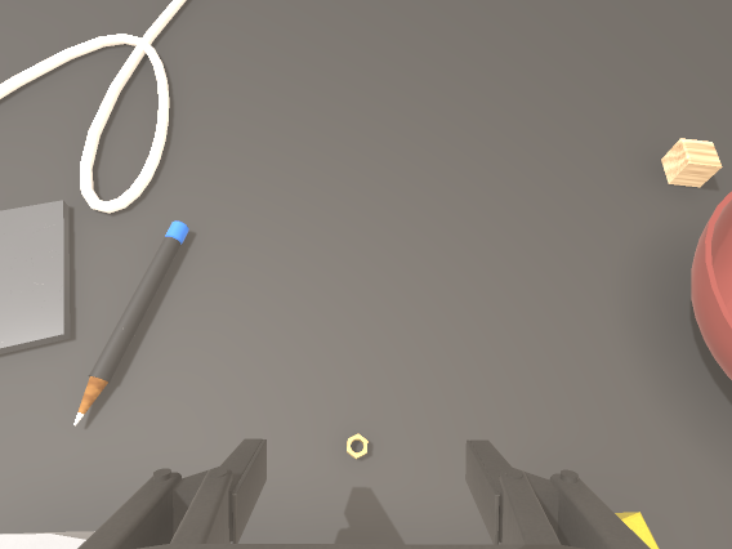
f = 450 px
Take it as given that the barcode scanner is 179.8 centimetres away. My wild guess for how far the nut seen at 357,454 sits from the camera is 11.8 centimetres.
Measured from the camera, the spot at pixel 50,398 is 22 centimetres away.
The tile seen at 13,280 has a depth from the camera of 24.2 centimetres.
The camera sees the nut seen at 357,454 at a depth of 21.2 centimetres.
